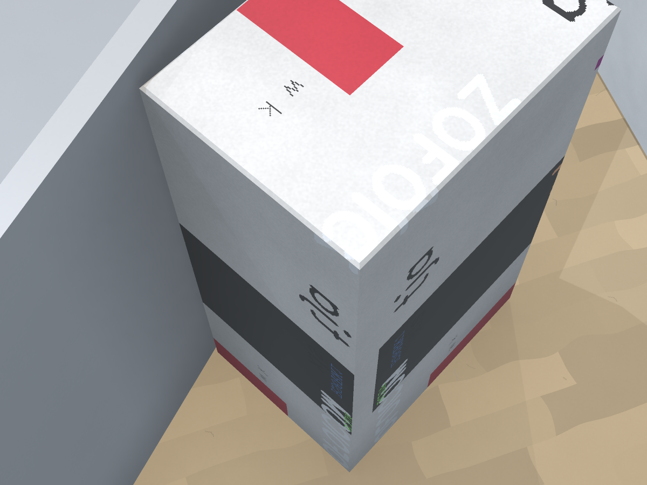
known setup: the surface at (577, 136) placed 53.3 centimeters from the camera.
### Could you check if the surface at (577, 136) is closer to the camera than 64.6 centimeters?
yes

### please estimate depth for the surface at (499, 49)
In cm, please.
29.1

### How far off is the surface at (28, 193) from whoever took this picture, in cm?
26.2

